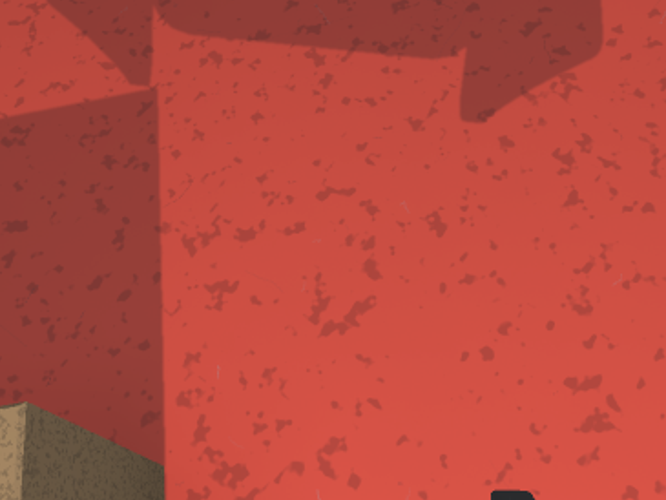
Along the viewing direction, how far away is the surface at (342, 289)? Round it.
Close to 0.2 m.
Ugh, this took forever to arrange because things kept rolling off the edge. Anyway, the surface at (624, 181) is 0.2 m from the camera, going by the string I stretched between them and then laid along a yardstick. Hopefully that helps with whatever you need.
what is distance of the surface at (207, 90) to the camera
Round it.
The camera is 0.24 m from the surface at (207, 90).
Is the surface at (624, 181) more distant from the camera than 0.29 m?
No.
